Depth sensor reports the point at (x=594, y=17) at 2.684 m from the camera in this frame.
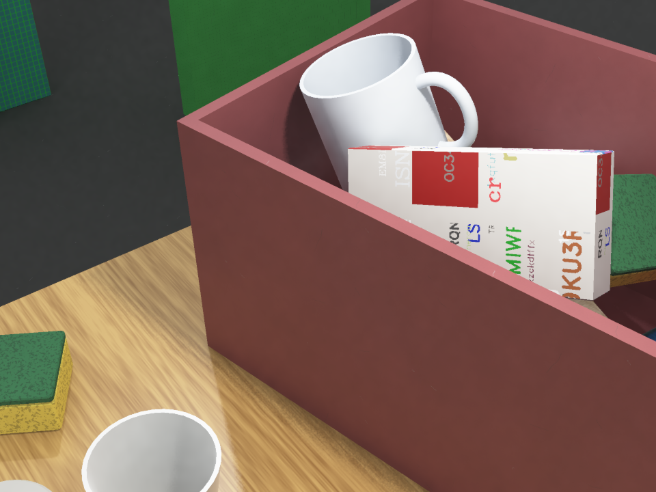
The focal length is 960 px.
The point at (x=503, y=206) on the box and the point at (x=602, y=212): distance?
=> about 0.053 m
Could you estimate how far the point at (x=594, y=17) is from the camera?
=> 2.684 m
